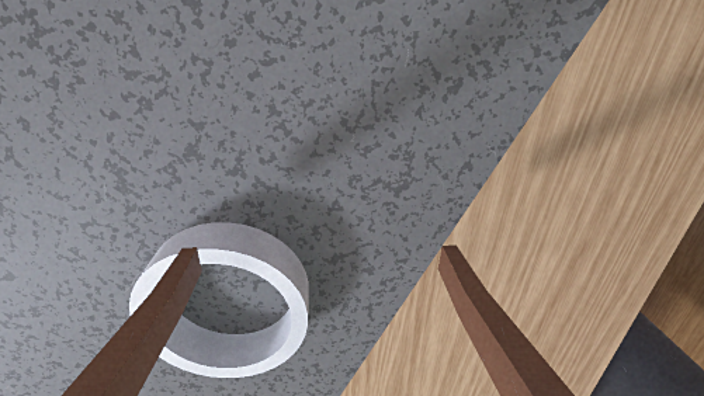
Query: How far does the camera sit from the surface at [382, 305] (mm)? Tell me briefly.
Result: The surface at [382, 305] sits 222 mm from the camera.
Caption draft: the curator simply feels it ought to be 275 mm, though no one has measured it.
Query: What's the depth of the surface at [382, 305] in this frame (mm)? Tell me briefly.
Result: The distance from the camera to the surface at [382, 305] is 222 mm.
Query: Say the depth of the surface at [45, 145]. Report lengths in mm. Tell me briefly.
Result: The z-distance from the camera to the surface at [45, 145] is 156 mm.
